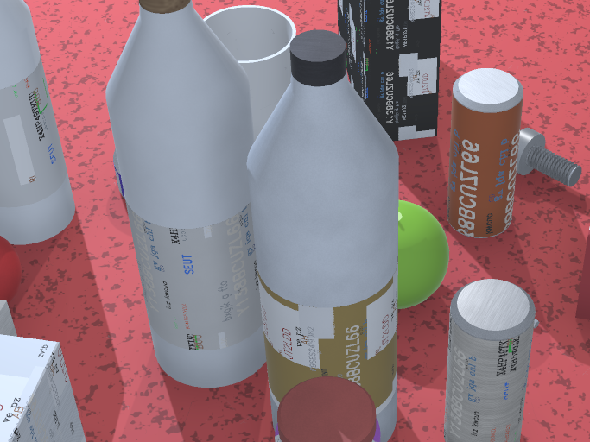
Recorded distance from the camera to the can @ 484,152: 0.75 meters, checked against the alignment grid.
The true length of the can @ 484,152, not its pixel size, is 0.11 meters.
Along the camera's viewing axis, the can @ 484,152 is 0.75 meters out.
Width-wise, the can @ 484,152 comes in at 0.04 meters.
